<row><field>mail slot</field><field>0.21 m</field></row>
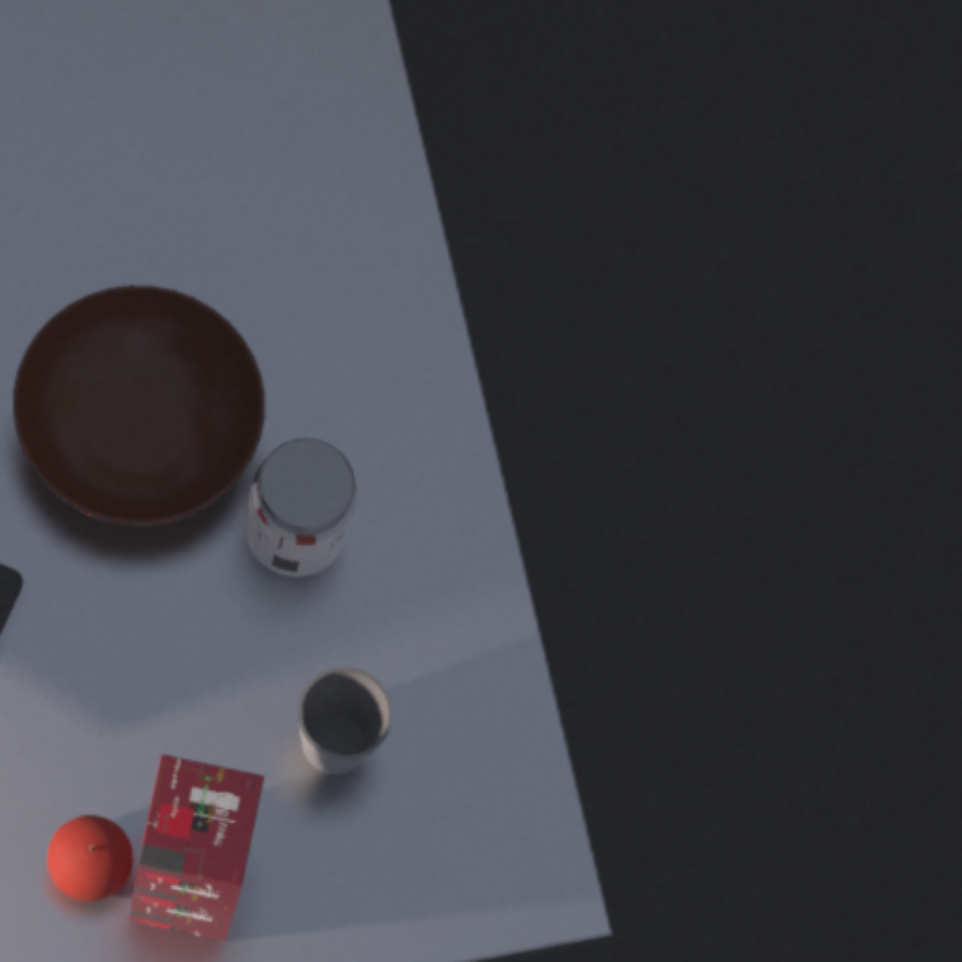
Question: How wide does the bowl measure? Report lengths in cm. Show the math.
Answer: Distance from the camera: about 253.7 cm
Edge pixels: (53, 319), (225, 491)
Span in the image = sqrt((225 - 53)^2 + (491 - 319)^2) = 243 px
Focal length: about 3510 px
Actual span = distance from the camera * span in the image / focal length = 253.7 * 243 / 3510 = 17.6 cm
